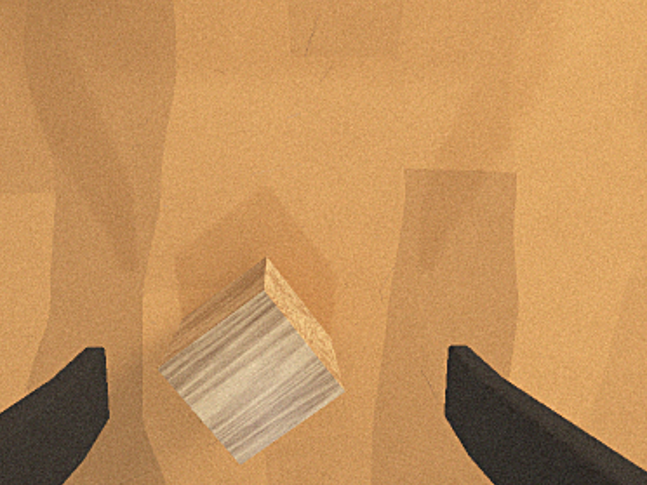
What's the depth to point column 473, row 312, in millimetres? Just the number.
209
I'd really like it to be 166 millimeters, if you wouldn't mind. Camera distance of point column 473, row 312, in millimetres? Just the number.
209
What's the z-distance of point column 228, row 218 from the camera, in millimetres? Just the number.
191
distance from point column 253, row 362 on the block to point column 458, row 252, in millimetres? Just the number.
95
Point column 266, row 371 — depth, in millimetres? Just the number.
160
